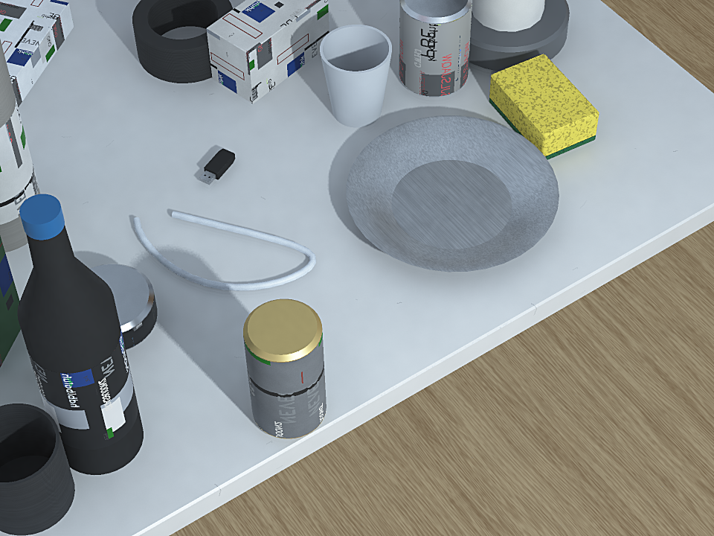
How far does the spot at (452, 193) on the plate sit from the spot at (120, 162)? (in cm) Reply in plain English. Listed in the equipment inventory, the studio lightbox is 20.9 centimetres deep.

Straight line: 34.2 centimetres.

